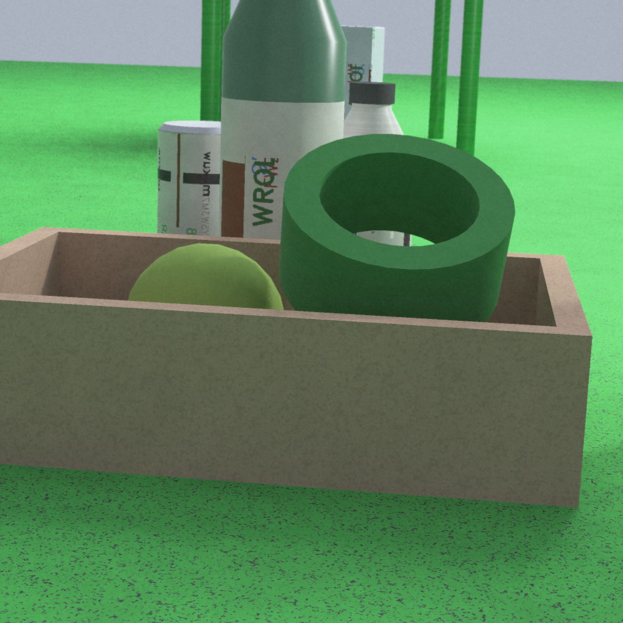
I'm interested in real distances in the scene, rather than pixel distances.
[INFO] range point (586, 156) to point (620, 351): 133.5 centimeters
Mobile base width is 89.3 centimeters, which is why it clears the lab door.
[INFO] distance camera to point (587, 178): 182.8 centimeters
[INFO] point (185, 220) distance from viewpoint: 95.3 centimeters
